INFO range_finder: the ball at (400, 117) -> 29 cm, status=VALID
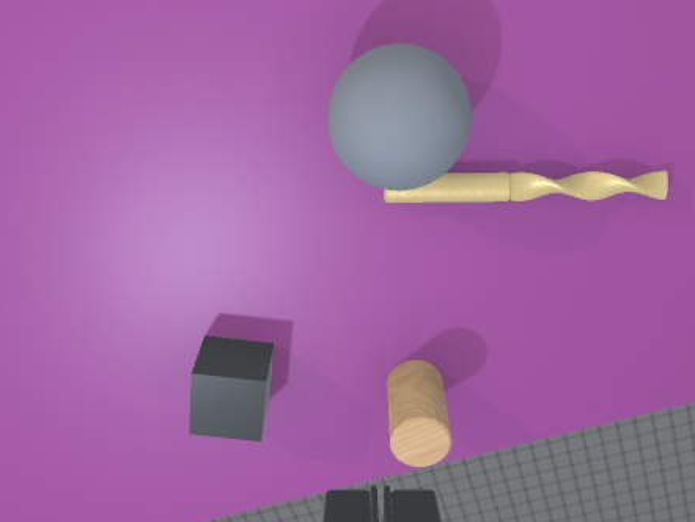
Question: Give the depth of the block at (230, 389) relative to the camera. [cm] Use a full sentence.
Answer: The block at (230, 389) sits 36.6cm from the camera.

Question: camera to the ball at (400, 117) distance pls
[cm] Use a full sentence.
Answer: Measured from the camera, the ball at (400, 117) is 29cm away.

